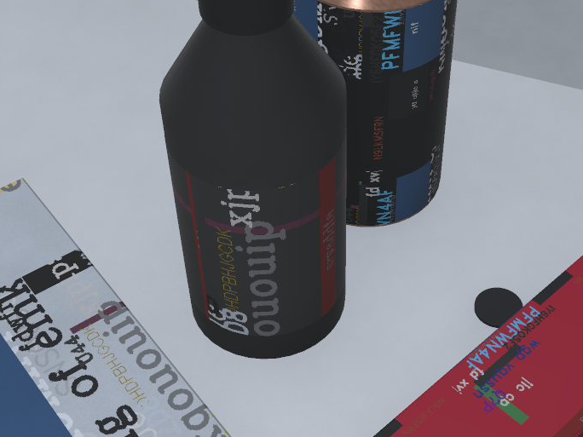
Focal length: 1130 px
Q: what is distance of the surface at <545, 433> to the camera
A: 371 millimetres
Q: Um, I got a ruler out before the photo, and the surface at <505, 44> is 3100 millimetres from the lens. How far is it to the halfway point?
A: 1550 millimetres
